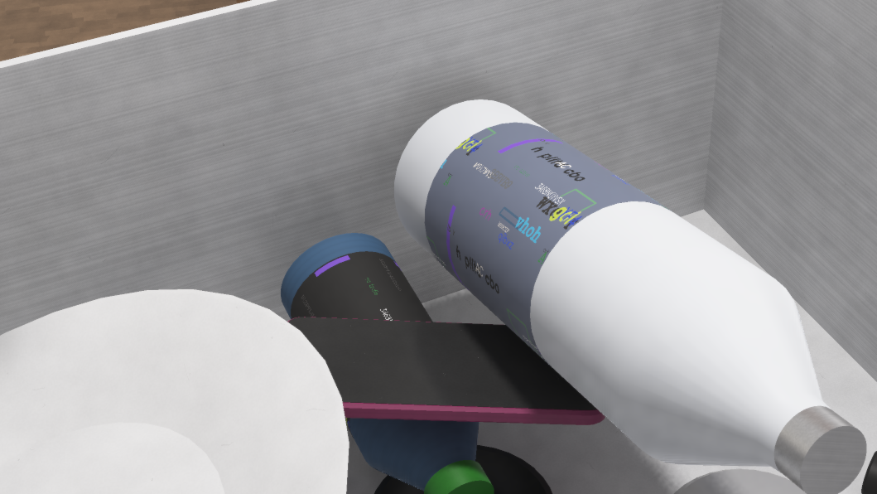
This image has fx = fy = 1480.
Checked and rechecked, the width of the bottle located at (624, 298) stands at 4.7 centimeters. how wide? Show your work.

Physical span ≈ 4.7 cm (from the question)
No estimate is needed, so the answer is 4.7 cm.
